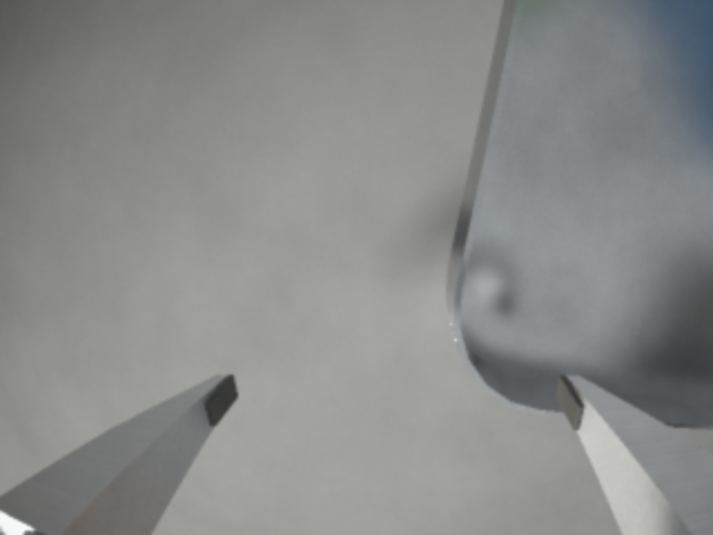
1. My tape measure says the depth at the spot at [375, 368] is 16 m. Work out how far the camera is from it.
Roughly 16 cm. The 16 m figure must have the wrong number or unit.
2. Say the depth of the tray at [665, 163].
12.5 cm.
